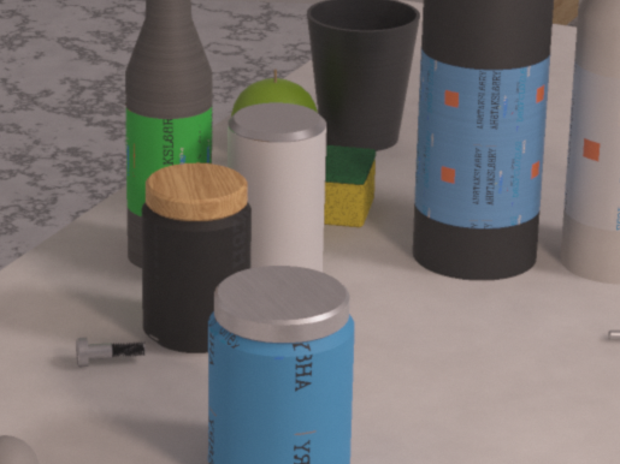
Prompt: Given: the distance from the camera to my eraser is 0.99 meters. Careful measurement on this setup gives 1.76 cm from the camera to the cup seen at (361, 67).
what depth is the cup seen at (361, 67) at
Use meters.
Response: About 1.76 meters, going by the photo. Is 1.76 cm a typo?

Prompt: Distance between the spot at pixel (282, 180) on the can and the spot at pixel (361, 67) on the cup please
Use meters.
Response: Around 0.28 meters.

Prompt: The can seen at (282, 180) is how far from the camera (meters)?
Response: Around 1.5 meters.

